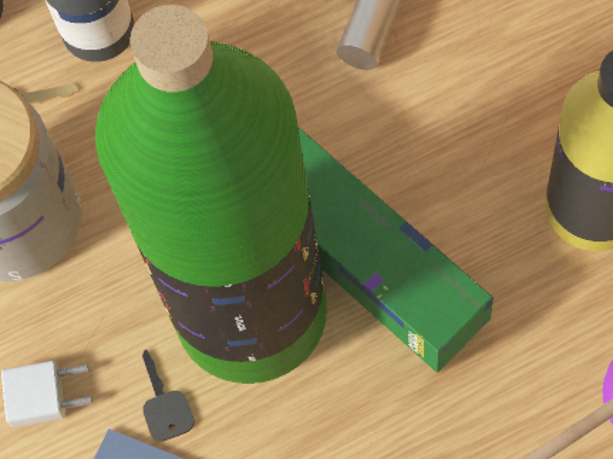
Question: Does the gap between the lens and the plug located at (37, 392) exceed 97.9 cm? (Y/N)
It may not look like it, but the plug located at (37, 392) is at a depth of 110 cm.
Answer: Y

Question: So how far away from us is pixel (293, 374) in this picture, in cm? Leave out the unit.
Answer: 111.2

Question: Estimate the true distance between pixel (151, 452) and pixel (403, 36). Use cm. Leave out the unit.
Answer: 38.2

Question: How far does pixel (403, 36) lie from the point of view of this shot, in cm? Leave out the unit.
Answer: 121.5

